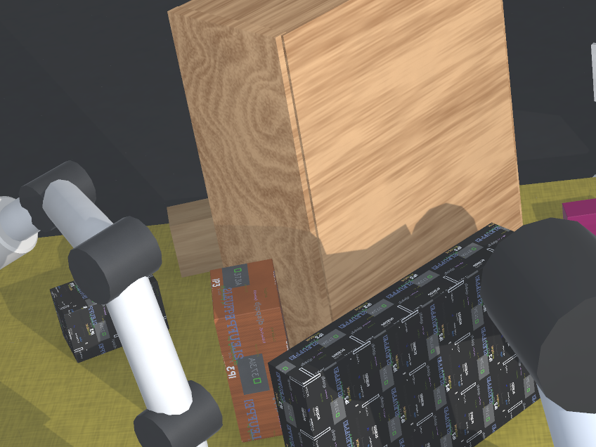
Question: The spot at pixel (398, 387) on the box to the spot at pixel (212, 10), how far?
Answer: Taking depth into account, the spot at pixel (398, 387) on the box and the spot at pixel (212, 10) are 0.44 m apart.

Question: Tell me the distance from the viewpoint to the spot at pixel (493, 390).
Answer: Relative to the camera, the spot at pixel (493, 390) sits at a depth of 1.39 m.

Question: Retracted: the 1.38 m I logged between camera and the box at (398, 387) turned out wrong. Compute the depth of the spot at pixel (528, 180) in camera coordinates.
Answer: The spot at pixel (528, 180) is at a depth of 3.28 m.

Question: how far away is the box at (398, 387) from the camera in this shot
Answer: The distance from the camera to the box at (398, 387) is 1.29 m.

